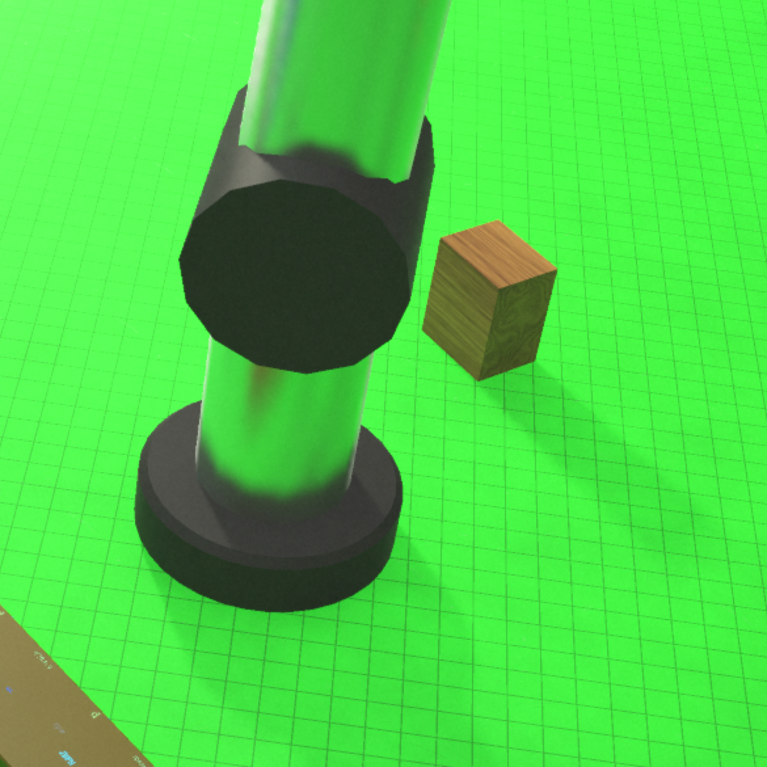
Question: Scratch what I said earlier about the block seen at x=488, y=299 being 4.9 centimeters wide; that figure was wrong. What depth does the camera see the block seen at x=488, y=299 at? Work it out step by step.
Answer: Actual span: about 6.4 cm
Edge pixels: (430, 285), (546, 314)
Apparent span = sqrt((546 - 430)^2 + (314 - 285)^2) = 120 px
Focal length: about 2100 px
Distance = focal length * actual span / apparent span = 2100 * 6.4 / 120 = 112.0 cm
